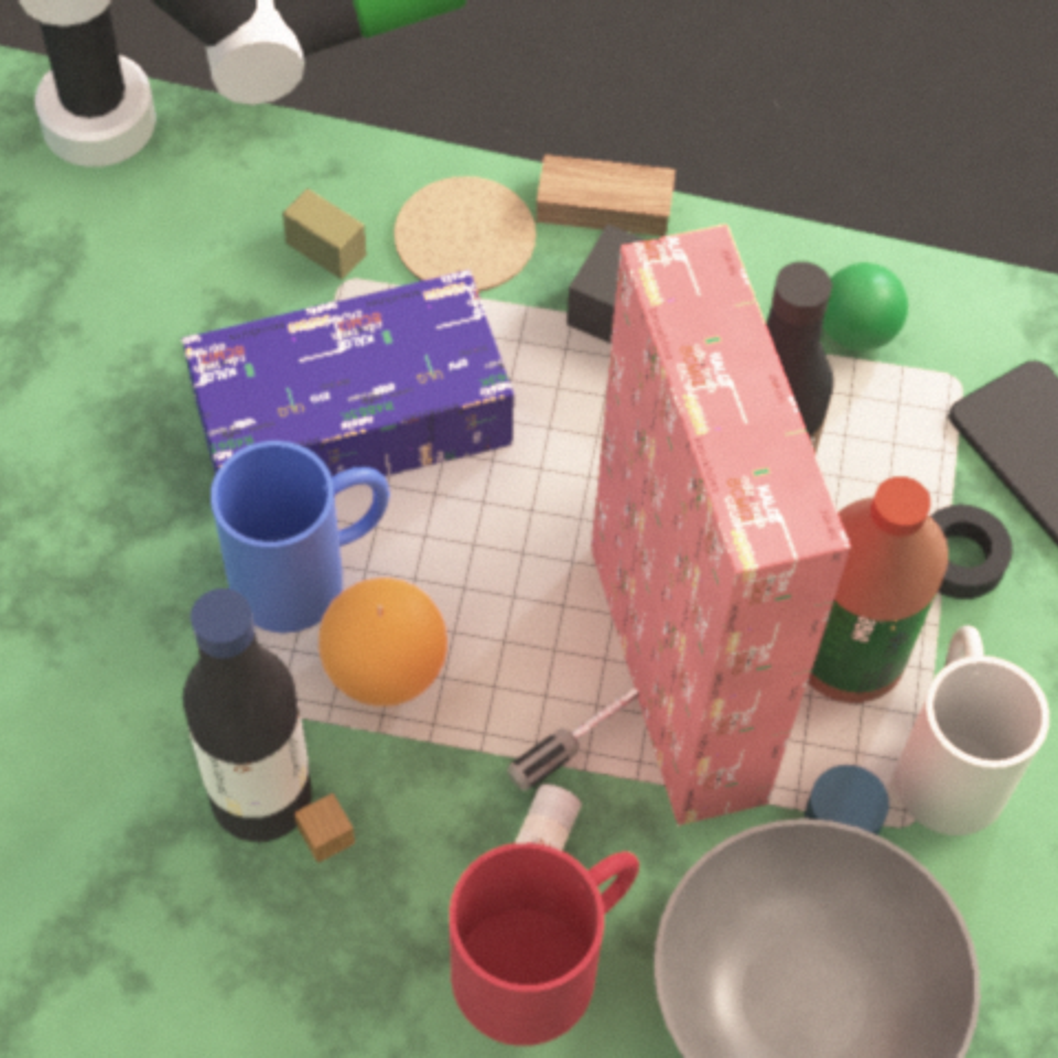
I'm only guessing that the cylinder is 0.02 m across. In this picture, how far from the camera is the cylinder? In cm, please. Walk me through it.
Actual size ≈ 4.4 cm
Edges: (812, 788), (889, 805)
Size in the image = √((889 − 812)² + (805 − 788)²) = 79 px
Focal length ≈ 2150 px
Distance from the camera = focal length × actual size / size in the image = 2150 × 4.4 / 79 = 119.7 cm
